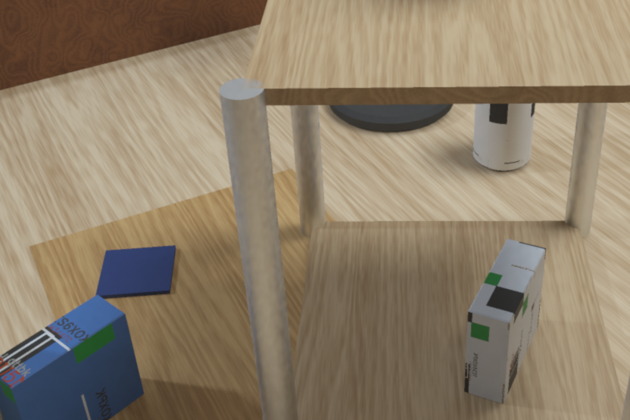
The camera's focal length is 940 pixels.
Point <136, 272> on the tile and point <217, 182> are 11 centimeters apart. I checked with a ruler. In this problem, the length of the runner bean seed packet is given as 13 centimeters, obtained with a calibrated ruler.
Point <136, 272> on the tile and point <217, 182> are 11 centimeters apart.
